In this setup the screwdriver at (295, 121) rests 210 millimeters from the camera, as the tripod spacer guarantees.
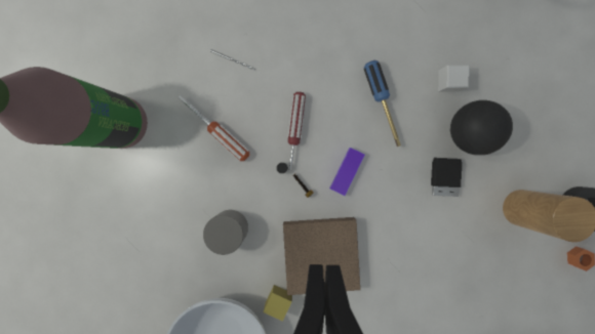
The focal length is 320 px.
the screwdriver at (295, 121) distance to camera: 210 millimeters.
